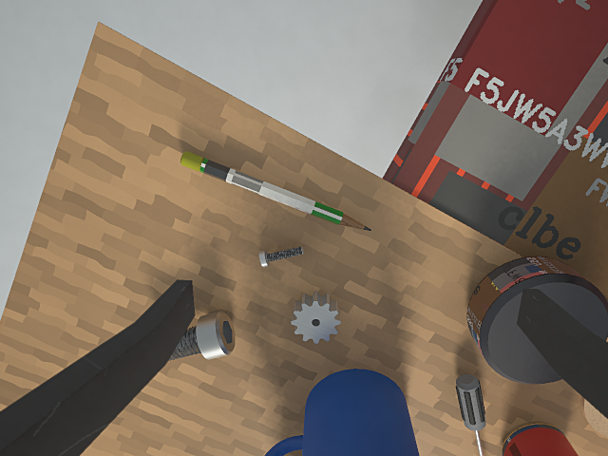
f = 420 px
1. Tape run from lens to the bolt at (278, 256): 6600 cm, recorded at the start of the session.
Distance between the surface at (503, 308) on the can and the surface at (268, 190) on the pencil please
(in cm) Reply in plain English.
About 16.7 cm apart.
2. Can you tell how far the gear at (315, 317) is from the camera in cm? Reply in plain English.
29.1 cm or so.
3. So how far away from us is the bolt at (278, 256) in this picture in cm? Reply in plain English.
6600 cm can't be right. It looks like about 28.4 cm.
